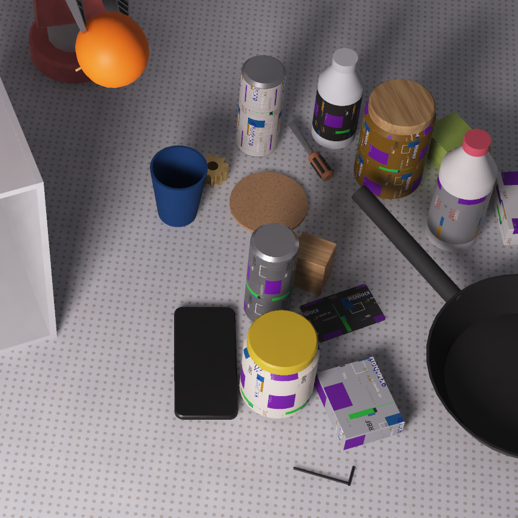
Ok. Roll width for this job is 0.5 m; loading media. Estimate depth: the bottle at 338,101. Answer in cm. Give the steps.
Physical span ≈ 5.5 cm
Endpoints: (316, 94), (361, 101)
Span in pixels = √((361 − 316)² + (101 − 94)²) = 46 px
Focal length ≈ 1480 px
Depth = focal length × physical span ÷ span in pixels = 1480 × 5.5 ÷ 46 = 177.0 cm
